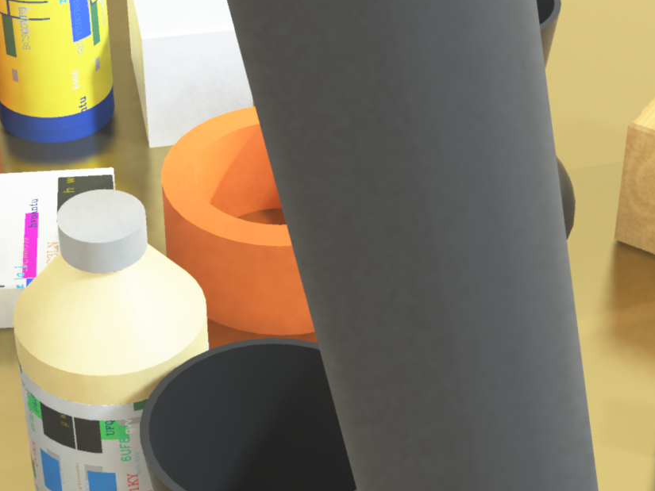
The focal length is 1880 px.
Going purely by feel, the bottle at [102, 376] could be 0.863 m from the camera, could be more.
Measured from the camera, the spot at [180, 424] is 0.64 m away.
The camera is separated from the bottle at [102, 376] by 0.635 m.
